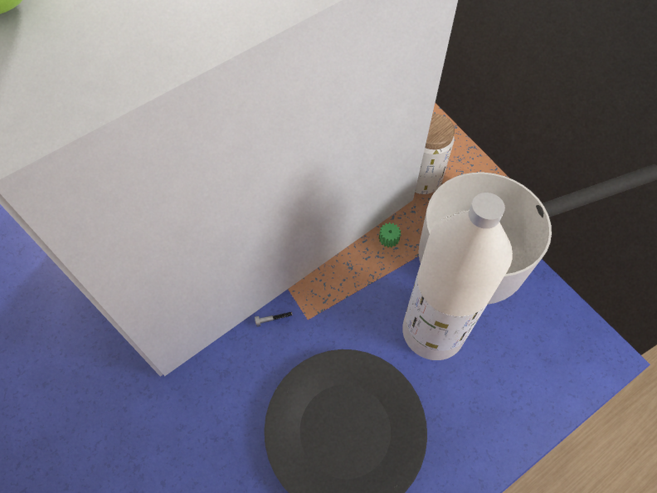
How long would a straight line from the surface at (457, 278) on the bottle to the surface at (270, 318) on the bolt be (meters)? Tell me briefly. Straight line: 0.314m.
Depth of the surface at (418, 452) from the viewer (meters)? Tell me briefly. About 0.669m from the camera.
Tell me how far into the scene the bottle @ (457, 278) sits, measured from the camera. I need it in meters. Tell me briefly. It's about 0.545m away.
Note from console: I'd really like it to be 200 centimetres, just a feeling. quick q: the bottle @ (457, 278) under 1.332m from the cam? yes
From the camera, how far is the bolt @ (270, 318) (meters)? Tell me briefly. Somewhere near 0.767m.
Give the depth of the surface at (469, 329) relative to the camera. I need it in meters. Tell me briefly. Around 0.664m.
